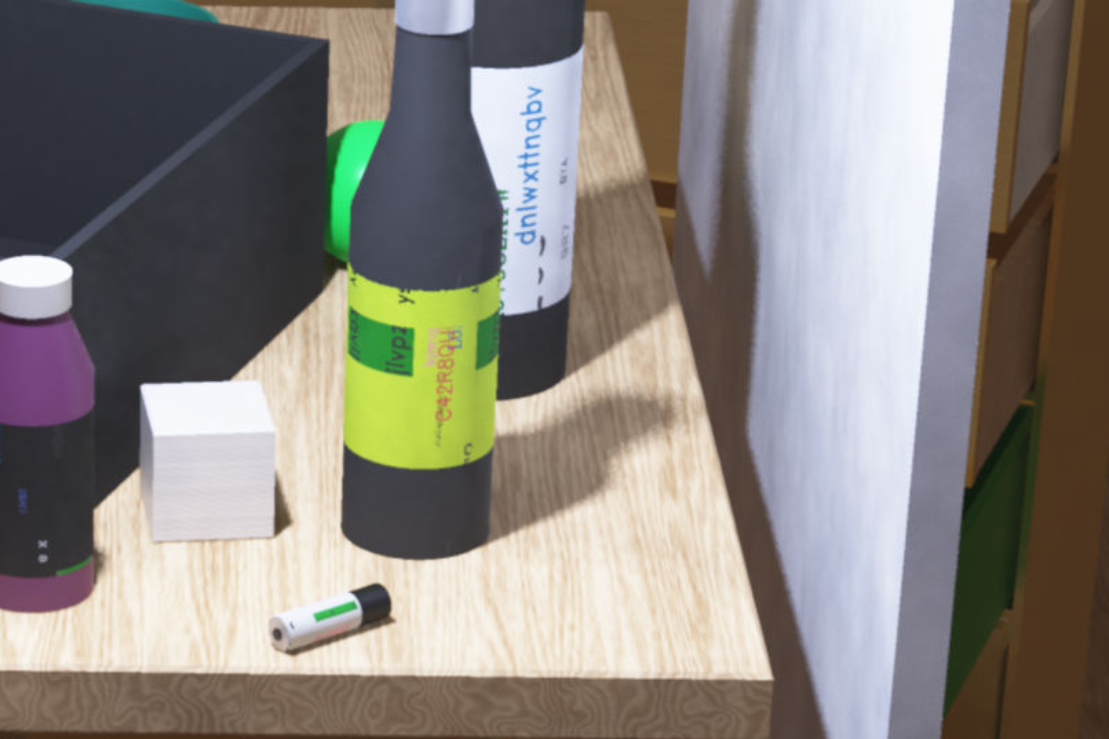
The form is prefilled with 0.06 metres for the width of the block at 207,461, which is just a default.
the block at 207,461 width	0.05 metres.
